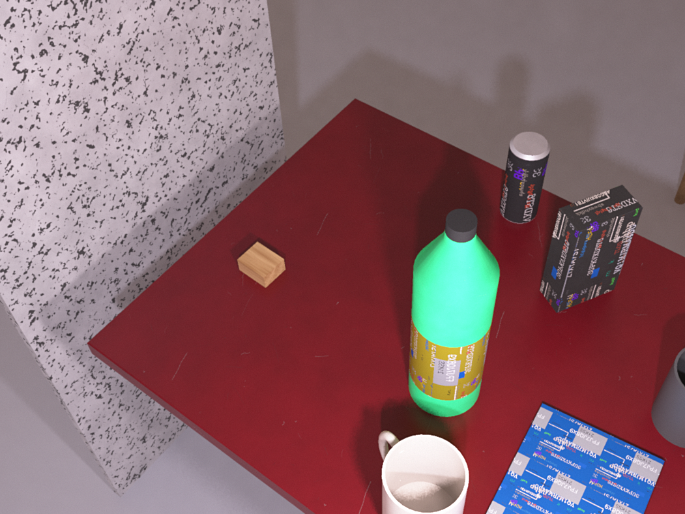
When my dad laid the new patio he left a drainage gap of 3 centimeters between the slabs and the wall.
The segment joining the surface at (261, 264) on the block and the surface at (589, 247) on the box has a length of 42.7 centimeters.
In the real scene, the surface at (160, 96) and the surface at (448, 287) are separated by 64.7 centimeters, point to point.
